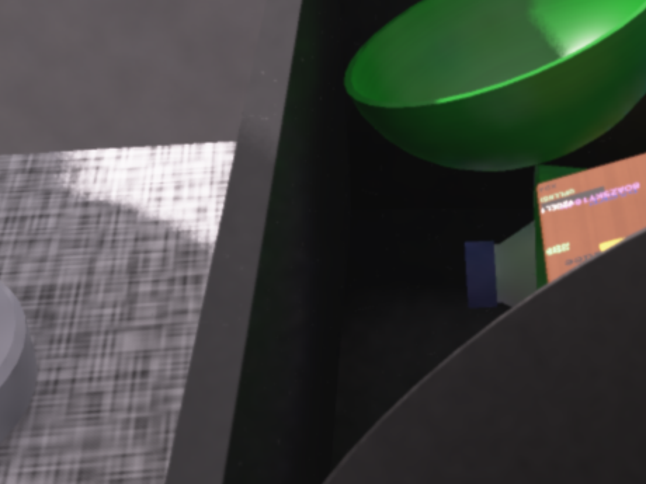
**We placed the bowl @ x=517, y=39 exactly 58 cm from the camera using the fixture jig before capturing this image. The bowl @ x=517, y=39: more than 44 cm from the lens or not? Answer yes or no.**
yes

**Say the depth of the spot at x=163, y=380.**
63.6 cm

